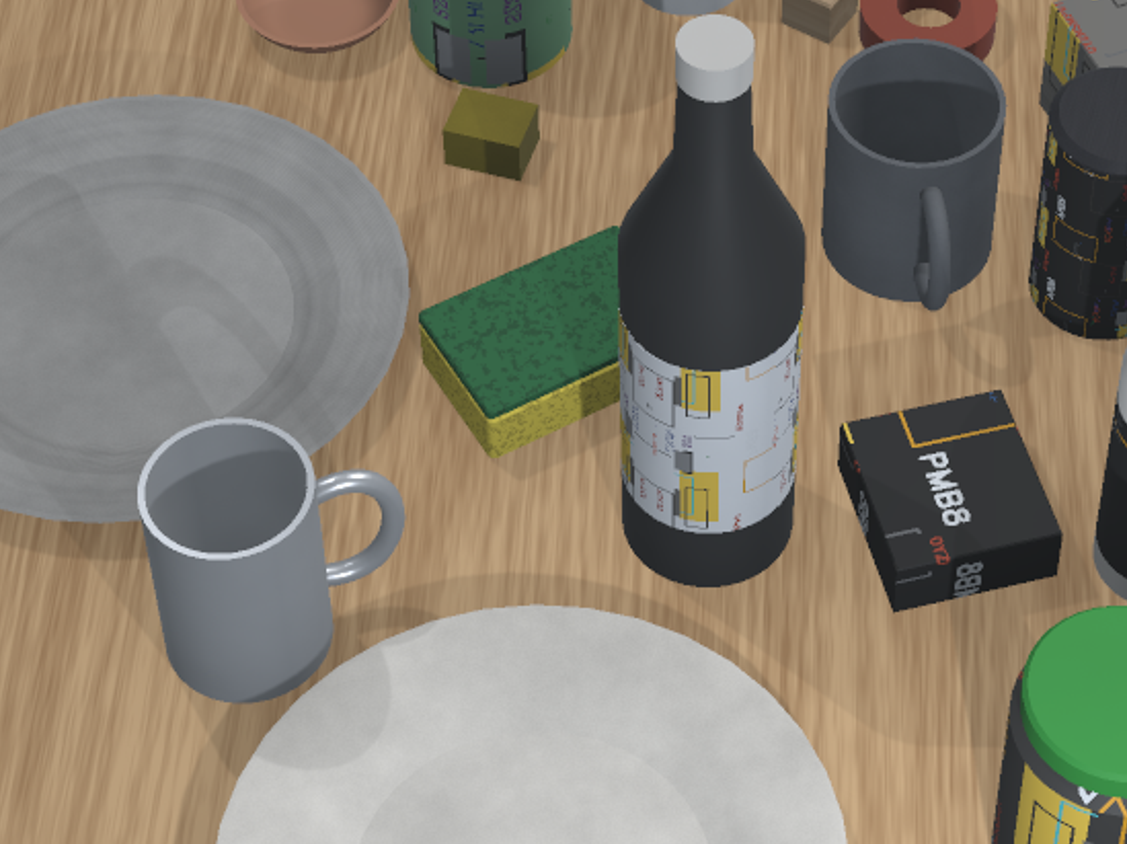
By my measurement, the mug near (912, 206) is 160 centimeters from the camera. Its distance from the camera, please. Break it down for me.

Depth = 160.0 cm (from the question)
So the depth is 160.0 cm.
